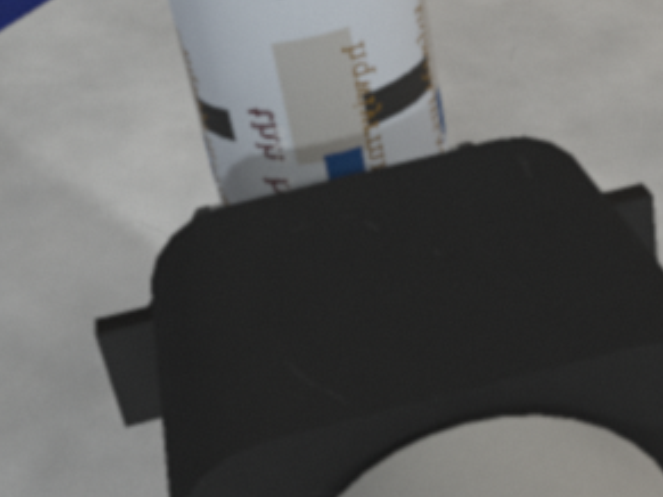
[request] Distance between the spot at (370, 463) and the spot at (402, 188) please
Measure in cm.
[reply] 5.6 cm
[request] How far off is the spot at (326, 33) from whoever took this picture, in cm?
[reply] 22.3 cm
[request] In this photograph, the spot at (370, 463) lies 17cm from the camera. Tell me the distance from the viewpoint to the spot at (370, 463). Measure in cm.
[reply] 17 cm
